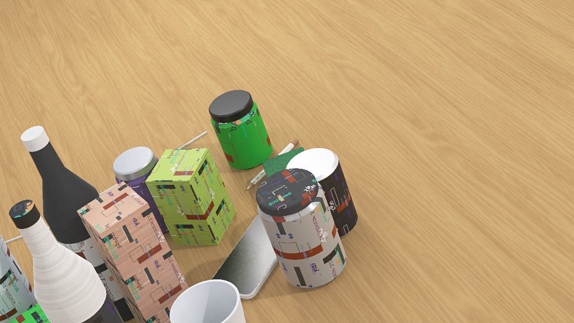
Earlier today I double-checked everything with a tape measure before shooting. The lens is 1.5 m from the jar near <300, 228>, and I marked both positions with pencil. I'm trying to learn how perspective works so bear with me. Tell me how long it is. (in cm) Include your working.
Distance ≈ 150.0 cm (from the question)
Endpoints: (279, 171), (320, 285)
Size in pixels = √((320 - 279)² + (285 - 171)²) = 121 px
Focal length ≈ 1040 px
True size = distance × size in pixels / focal length = 150.0 × 121 / 1040 = 17.5 cm
